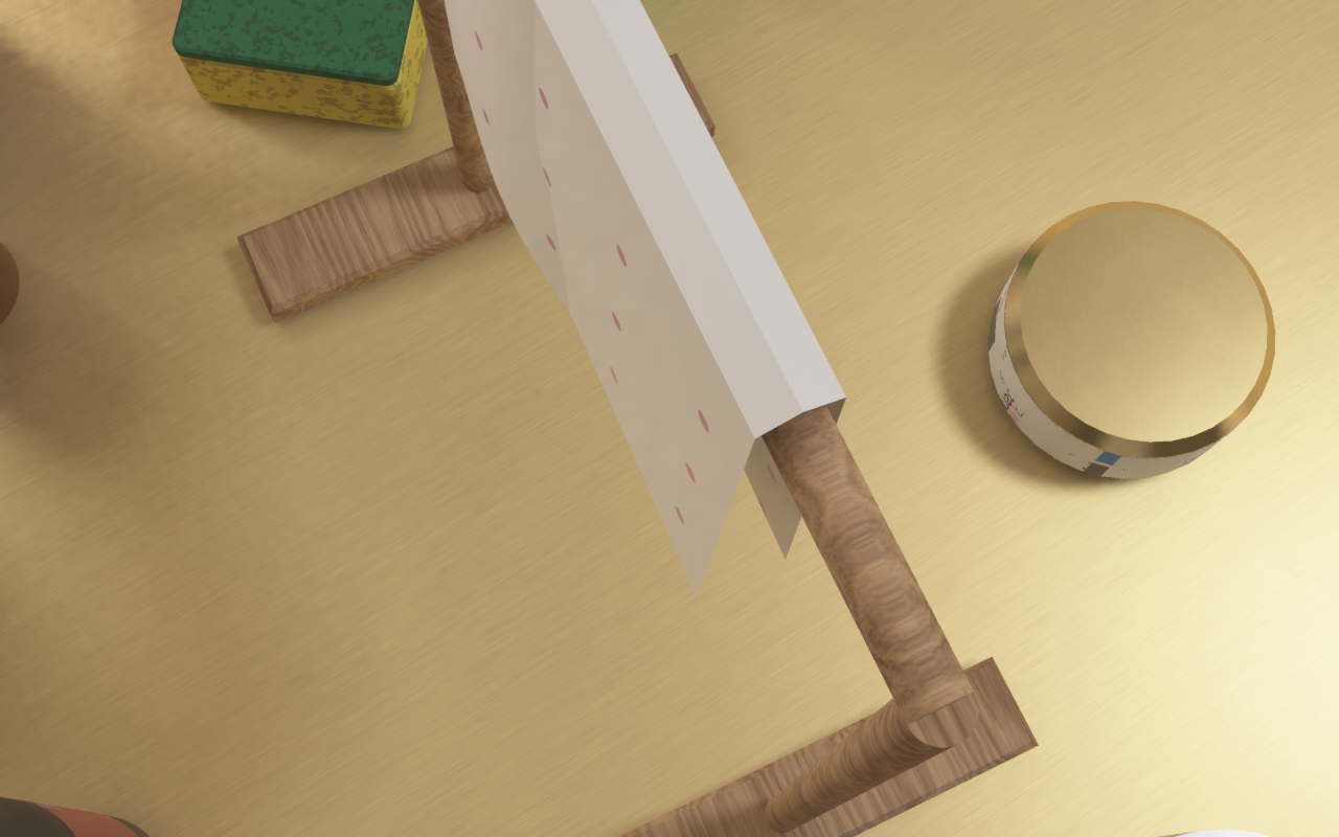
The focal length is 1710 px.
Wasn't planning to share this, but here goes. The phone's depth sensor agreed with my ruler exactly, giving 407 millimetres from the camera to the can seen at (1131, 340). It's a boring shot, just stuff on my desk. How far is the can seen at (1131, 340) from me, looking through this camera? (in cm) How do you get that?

Depth = 40.7 cm, as given
There's nothing to calculate: the depth is 40.7 cm.
